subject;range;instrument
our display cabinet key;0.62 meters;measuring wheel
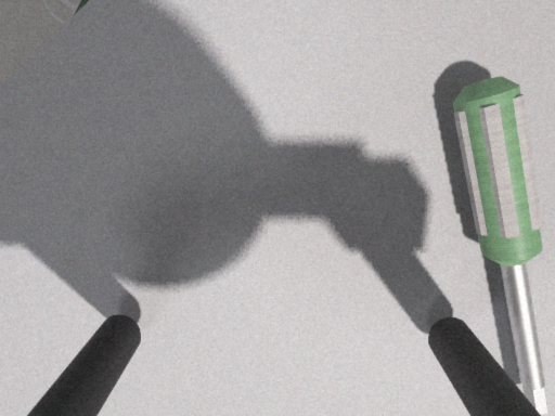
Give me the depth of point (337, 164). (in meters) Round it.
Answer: approx. 0.1 meters
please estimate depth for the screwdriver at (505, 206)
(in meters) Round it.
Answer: approx. 0.09 meters
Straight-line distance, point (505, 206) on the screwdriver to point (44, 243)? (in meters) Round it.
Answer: approx. 0.13 meters
